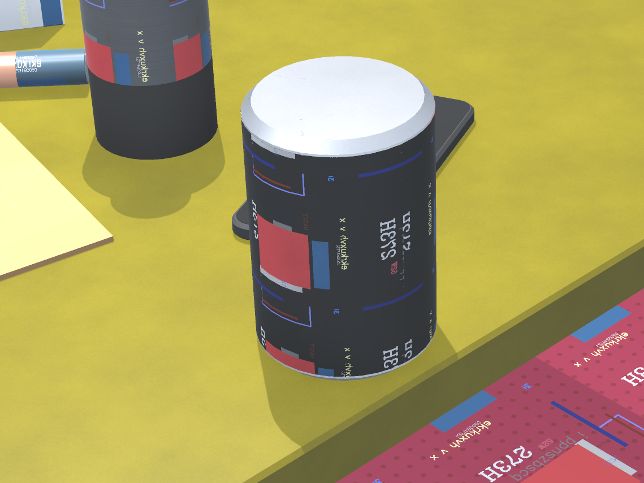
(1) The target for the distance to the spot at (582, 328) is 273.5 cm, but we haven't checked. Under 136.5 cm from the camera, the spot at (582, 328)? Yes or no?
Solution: no
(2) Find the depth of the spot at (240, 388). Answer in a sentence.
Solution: Its depth is about 72.7 cm.
